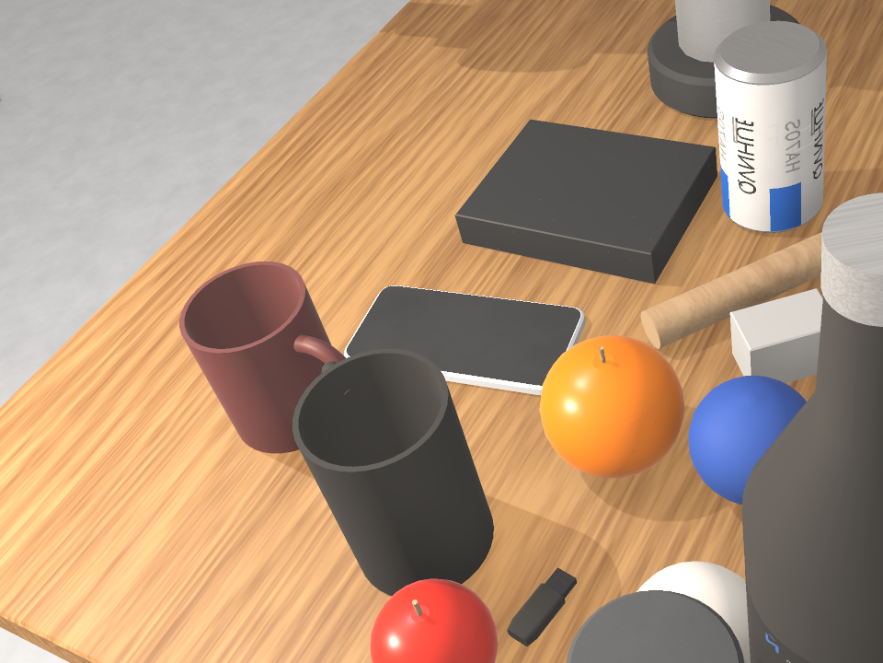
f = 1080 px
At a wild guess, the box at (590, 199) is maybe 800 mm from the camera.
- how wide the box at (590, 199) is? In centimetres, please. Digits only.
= 15
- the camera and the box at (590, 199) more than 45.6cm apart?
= Yep
